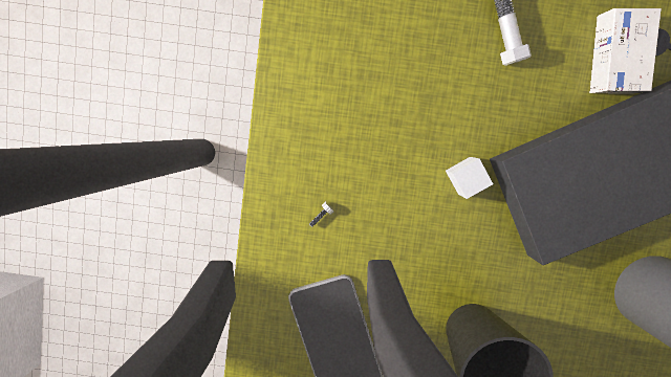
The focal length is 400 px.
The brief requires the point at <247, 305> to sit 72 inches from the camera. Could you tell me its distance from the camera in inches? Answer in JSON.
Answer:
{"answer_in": 17.9}
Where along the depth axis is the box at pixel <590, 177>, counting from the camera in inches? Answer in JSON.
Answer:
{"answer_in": 15.4}
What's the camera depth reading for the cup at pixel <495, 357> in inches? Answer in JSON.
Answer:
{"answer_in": 17}
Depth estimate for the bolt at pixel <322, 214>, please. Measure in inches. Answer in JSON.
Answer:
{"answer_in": 16.9}
